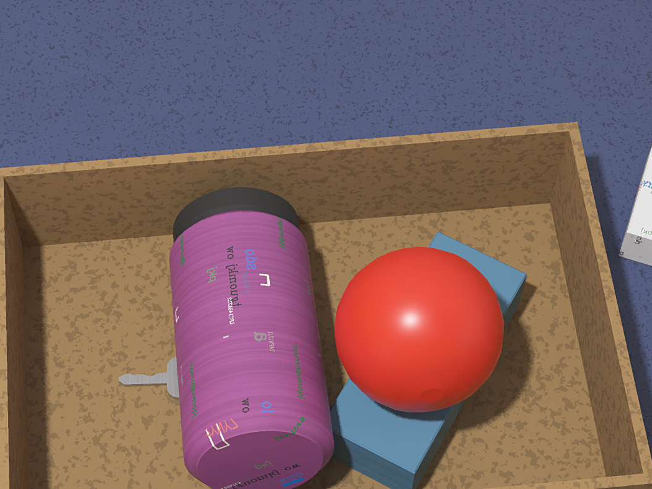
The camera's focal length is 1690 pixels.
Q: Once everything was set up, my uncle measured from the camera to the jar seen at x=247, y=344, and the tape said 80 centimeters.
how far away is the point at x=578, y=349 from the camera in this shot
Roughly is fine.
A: approximately 90 centimeters
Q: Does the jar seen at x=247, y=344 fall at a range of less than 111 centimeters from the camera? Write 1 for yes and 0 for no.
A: 1
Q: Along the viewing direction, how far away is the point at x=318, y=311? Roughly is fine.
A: approximately 90 centimeters
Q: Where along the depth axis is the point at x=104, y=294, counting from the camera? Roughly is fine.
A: approximately 91 centimeters
